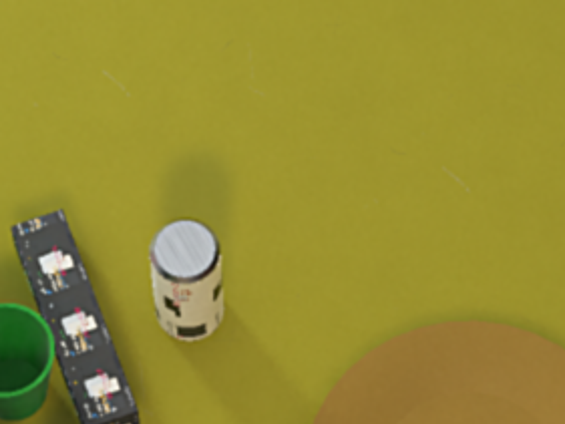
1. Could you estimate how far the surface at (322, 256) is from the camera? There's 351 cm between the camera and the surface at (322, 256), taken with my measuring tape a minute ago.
351 cm.
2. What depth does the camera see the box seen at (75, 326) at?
Approx. 344 cm.
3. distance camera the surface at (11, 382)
Approx. 346 cm.
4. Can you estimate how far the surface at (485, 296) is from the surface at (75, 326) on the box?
Approx. 39 cm.
